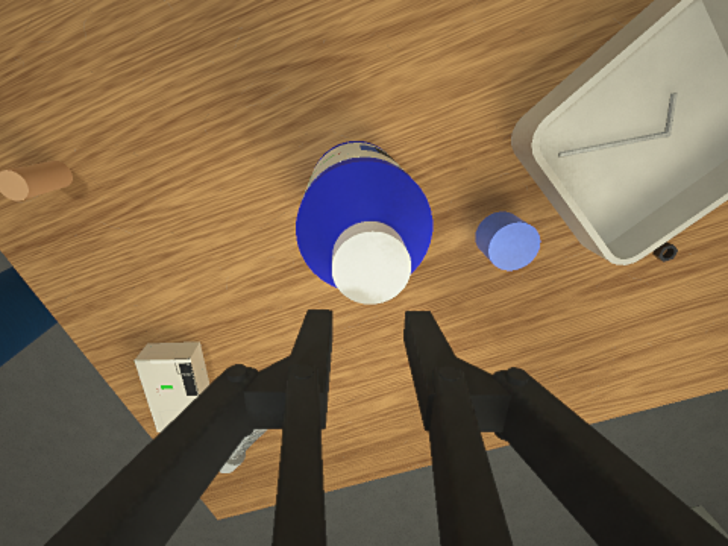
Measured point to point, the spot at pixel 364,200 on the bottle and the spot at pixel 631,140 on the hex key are 22.4 cm apart.
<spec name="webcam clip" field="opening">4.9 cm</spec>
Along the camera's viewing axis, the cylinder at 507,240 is 27 cm out.
